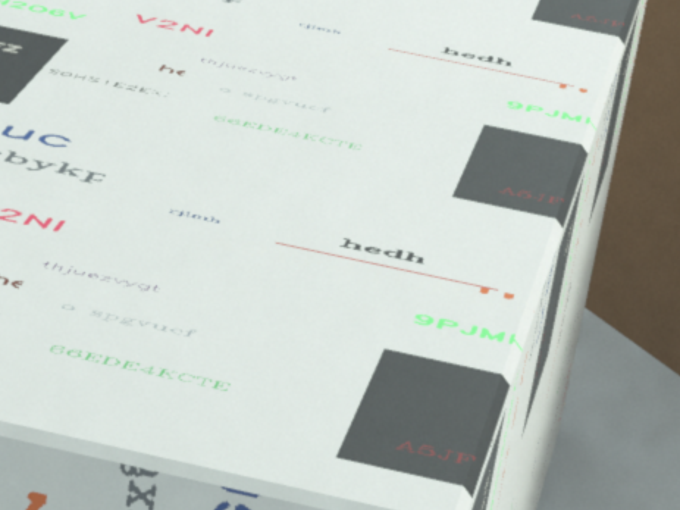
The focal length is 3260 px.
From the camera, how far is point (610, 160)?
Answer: Somewhere near 38.1 cm.
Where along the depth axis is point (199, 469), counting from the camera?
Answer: Estimated at 23.1 cm.
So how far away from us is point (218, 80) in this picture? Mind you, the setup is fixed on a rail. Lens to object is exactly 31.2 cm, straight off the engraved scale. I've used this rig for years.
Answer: No need to estimate: it's 31.2 cm.
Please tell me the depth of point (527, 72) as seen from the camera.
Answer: The depth is 33 cm.
